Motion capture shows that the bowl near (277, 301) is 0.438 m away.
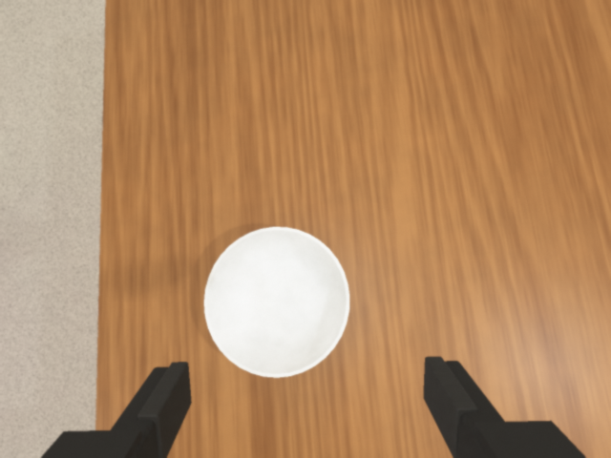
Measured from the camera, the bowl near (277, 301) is 0.438 m away.
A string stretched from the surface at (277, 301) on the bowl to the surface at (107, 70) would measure 0.398 m.
